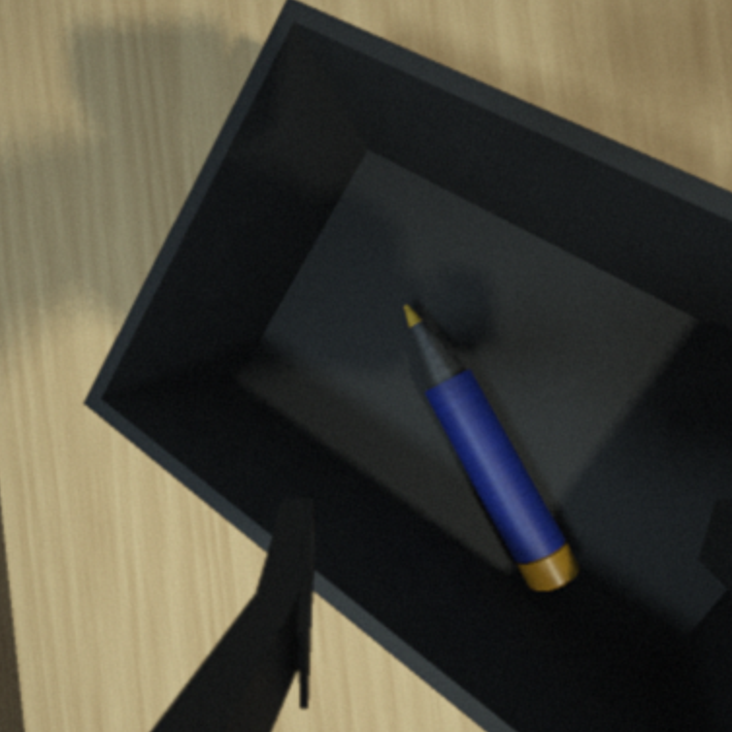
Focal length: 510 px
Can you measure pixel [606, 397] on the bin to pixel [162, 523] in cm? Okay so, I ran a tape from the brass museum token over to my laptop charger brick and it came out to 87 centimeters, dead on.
20
